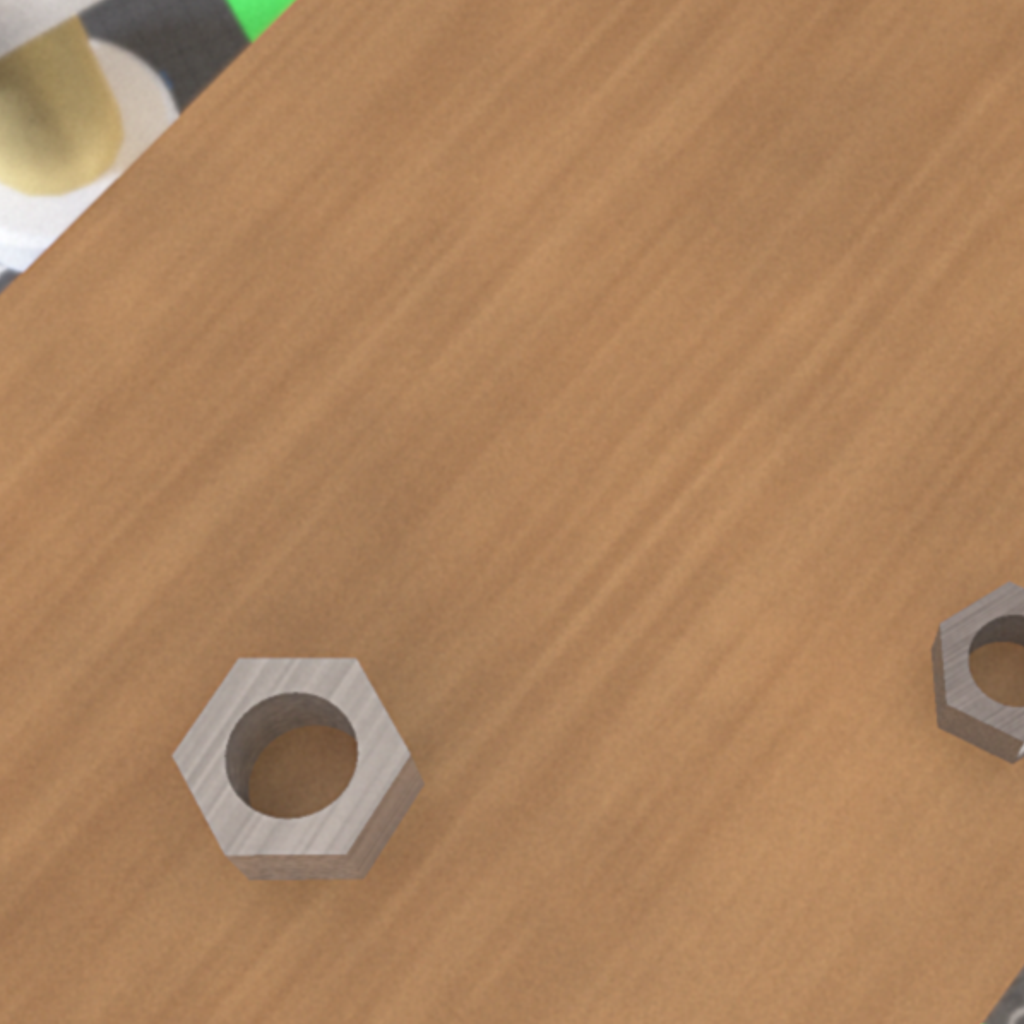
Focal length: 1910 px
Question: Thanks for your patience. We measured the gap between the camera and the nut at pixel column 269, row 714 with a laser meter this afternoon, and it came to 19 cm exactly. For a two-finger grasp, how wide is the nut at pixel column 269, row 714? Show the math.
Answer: Depth ≈ 19.0 cm (from the question)
Edges: (208, 819), (390, 721)
Size in pixels = √((390 − 208)² + (819 − 721)²) = 207 px
Actual size = depth × size in pixels / focal length = 19.0 × 207 / 1910 = 2.1 cm
